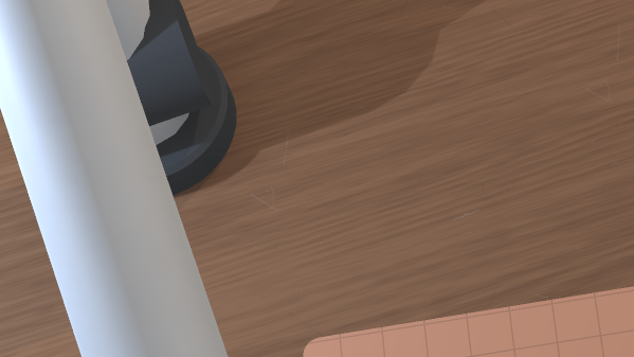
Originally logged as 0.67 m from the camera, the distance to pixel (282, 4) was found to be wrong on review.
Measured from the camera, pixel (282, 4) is 1.76 m away.
